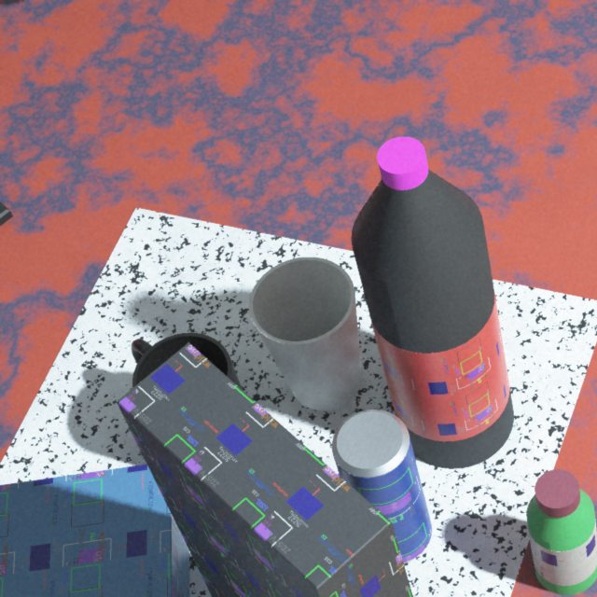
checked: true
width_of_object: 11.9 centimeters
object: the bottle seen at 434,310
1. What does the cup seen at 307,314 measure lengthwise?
16.7 centimeters.
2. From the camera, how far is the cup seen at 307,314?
It's 193.6 centimeters away.
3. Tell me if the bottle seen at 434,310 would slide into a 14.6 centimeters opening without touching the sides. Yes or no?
Yes.
